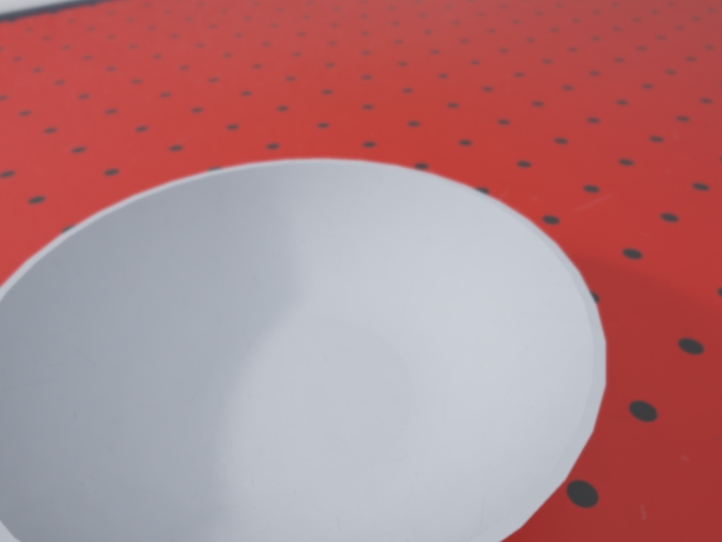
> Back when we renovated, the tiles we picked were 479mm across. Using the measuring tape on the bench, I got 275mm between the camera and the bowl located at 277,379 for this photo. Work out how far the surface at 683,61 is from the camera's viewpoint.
Depth: 622mm.
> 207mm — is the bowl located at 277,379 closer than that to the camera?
no
